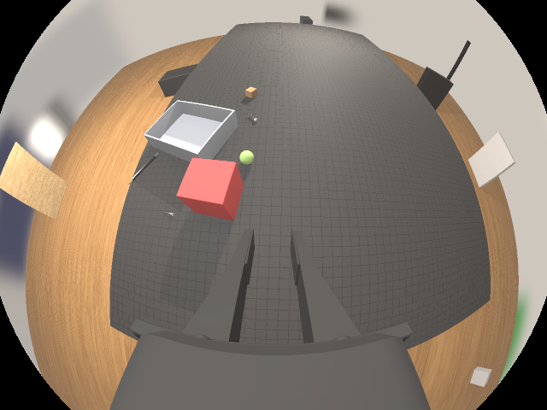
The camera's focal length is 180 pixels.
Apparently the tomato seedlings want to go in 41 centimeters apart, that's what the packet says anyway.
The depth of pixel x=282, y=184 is 34.9 centimeters.
